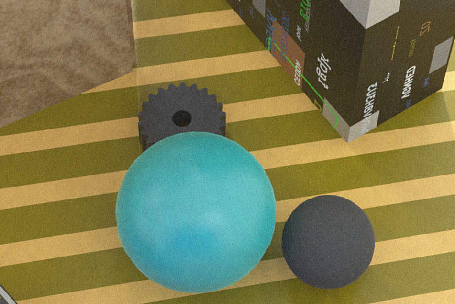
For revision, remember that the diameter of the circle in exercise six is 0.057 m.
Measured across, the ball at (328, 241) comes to 0.039 m.
